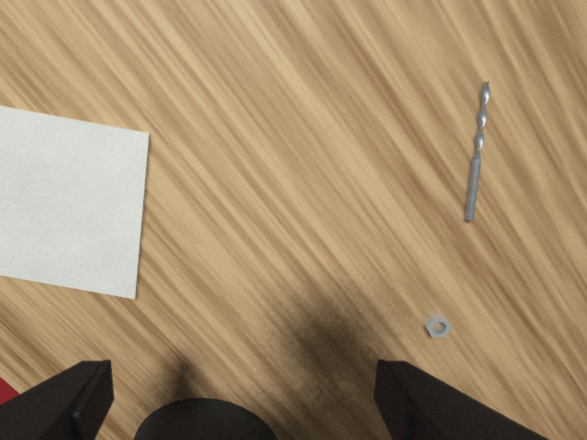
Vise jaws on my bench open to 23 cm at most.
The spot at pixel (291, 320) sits 18.3 cm from the camera.
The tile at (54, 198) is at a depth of 15.6 cm.
